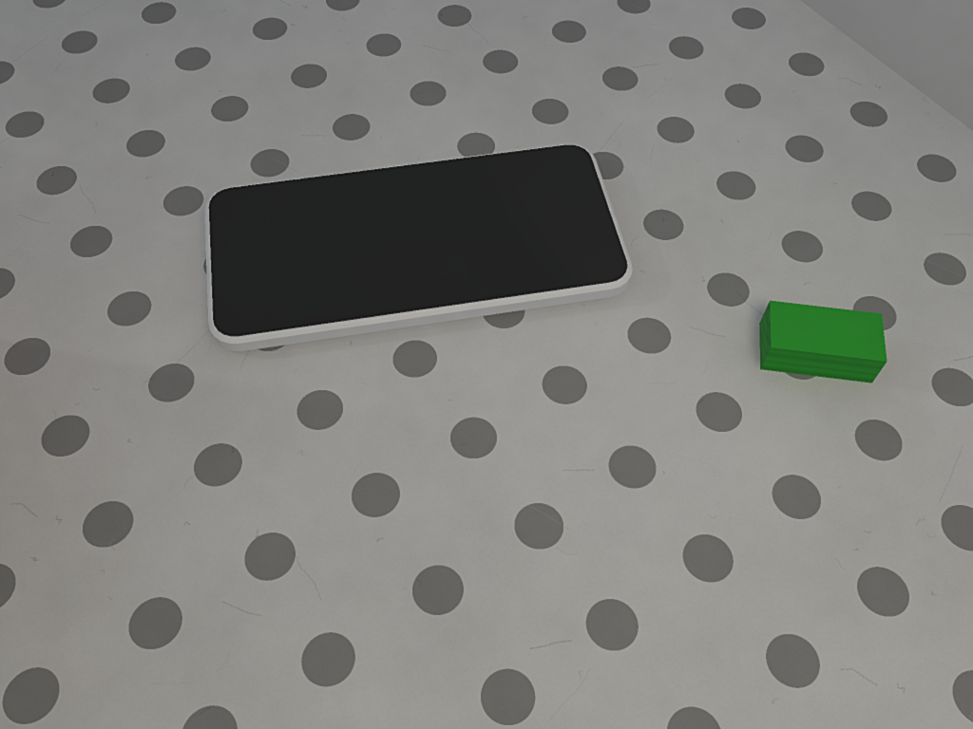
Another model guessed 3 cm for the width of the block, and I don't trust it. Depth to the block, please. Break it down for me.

Physical span ≈ 2.4 cm
Endpoints: (819, 376), (827, 308)
Span in pixels = √((827 - 819)² + (376 - 308)²) = 68 px
Focal length ≈ 930 px
Depth = focal length × physical span / span in pixels = 930 × 2.4 / 68 = 32.8 cm
